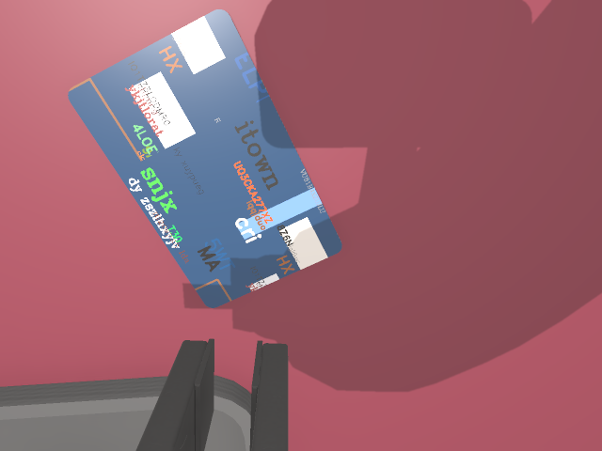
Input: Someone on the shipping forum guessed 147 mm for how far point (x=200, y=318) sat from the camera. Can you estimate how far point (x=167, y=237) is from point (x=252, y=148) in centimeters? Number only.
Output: 4.2
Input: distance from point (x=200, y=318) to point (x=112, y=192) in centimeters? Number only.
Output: 5.5
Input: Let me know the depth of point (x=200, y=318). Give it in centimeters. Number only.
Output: 17.5
